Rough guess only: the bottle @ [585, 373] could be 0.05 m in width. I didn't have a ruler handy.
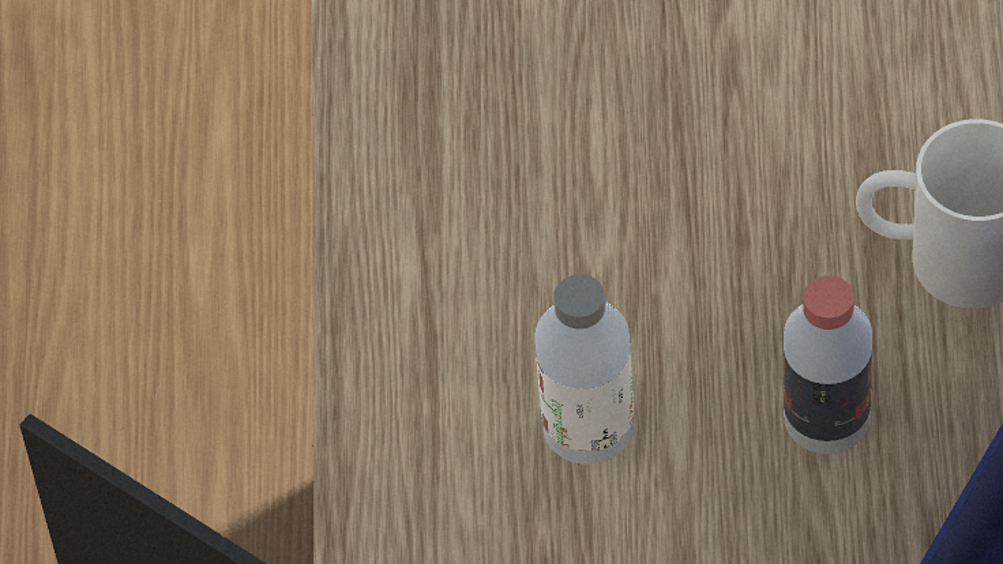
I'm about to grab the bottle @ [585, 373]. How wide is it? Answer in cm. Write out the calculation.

Depth ≈ 274.5 cm
Endpoints: (537, 372), (629, 365)
Apparent size = √((629 − 537)² + (372 − 365)²) = 92 px
Focal length ≈ 4590 px
Real size = depth × apparent size ÷ focal length = 274.5 × 92 ÷ 4590 = 5.5 cm
